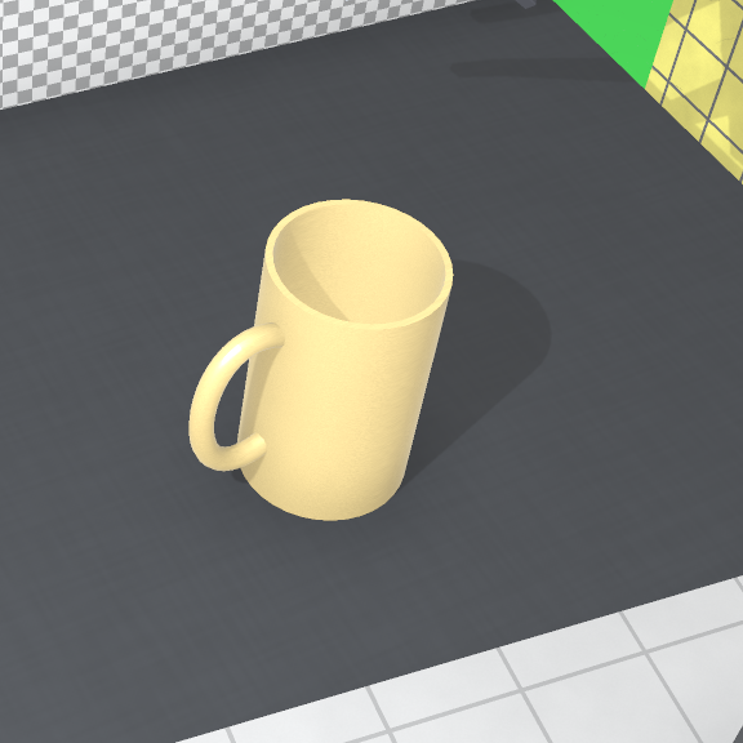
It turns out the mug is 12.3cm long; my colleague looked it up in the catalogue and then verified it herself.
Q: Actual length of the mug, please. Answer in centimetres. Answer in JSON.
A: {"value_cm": 12.3}
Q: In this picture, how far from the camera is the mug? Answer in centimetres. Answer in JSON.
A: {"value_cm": 62.9}
